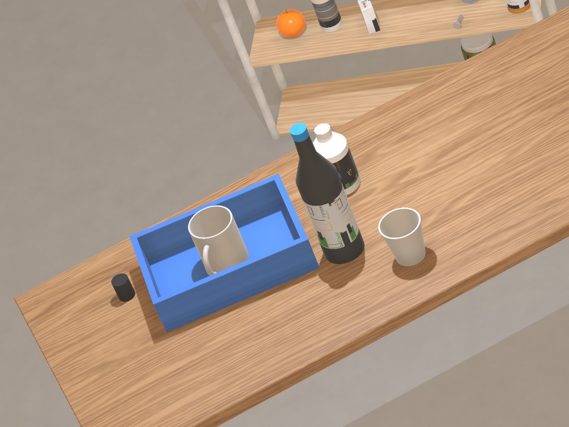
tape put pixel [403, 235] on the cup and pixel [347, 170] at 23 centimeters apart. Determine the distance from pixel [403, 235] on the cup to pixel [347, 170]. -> 23 centimeters
